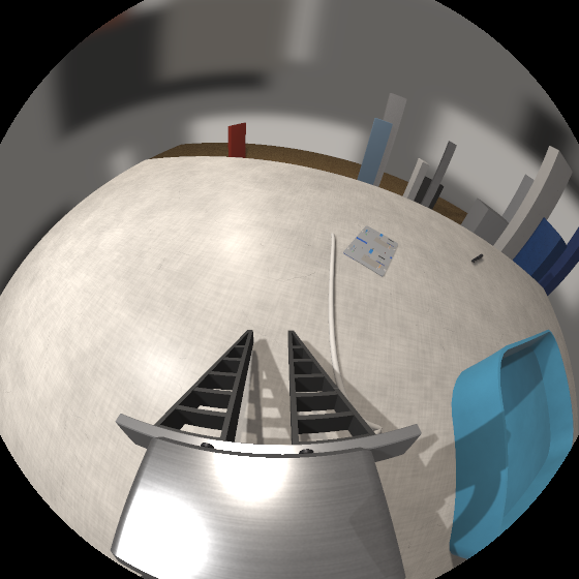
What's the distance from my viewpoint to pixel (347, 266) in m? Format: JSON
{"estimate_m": 0.212}
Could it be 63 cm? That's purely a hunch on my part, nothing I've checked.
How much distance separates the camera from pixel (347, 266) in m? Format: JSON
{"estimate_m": 0.212}
